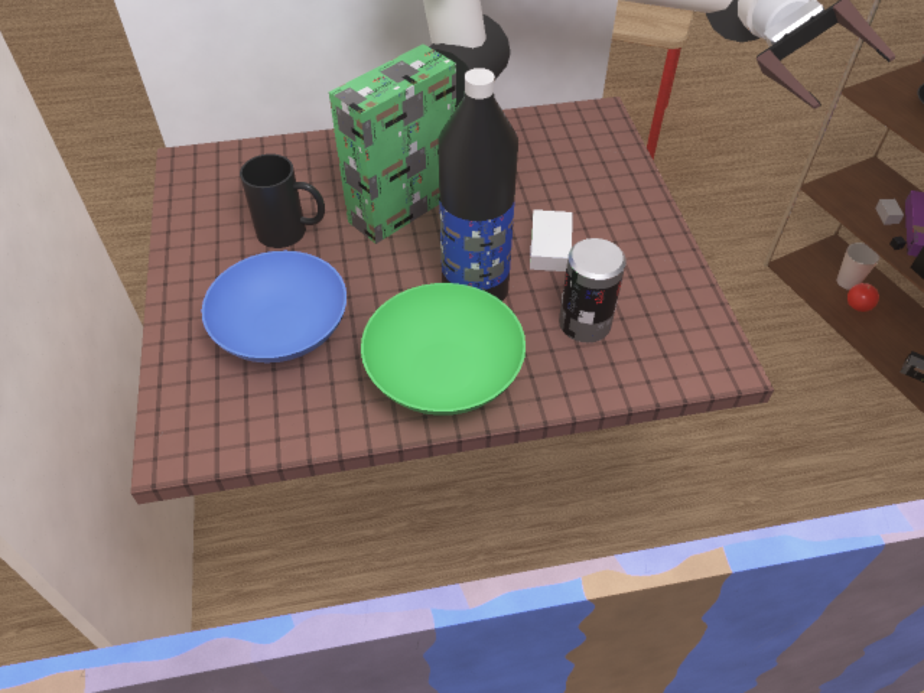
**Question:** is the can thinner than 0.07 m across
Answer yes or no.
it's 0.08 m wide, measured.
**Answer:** No.

